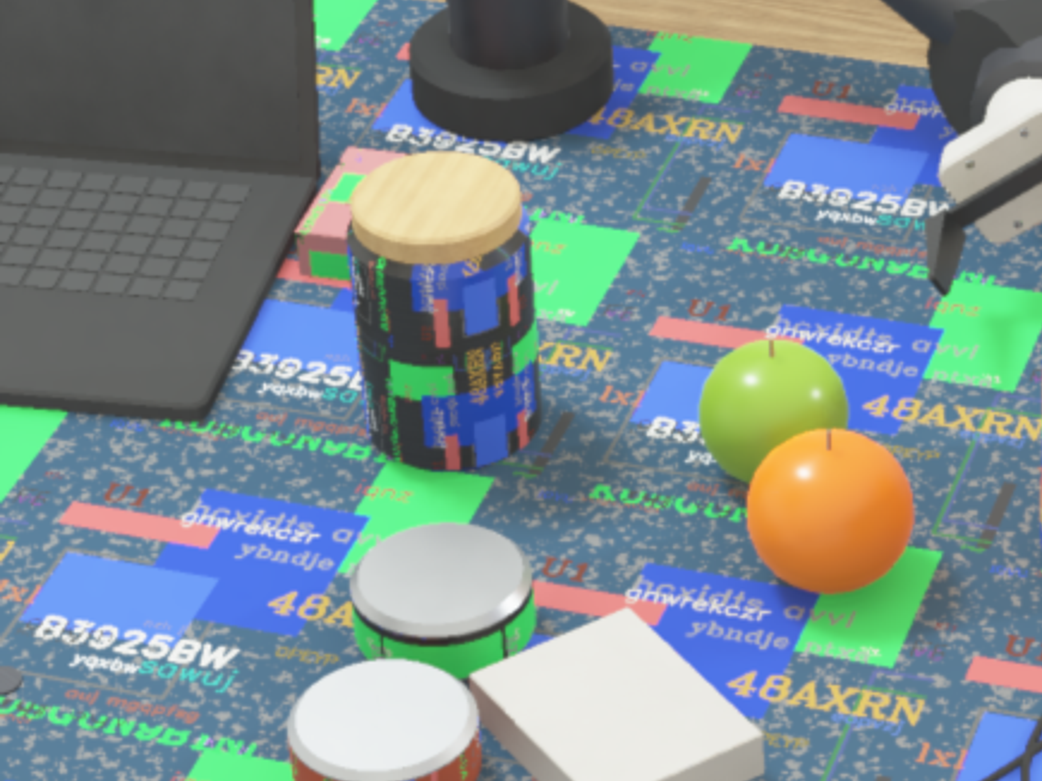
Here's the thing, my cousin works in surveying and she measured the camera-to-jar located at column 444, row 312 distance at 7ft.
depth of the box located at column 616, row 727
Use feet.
~7ft
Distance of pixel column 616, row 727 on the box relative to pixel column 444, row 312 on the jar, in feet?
~1ft
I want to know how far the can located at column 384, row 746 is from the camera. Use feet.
~6ft
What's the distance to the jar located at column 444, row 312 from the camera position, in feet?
7ft
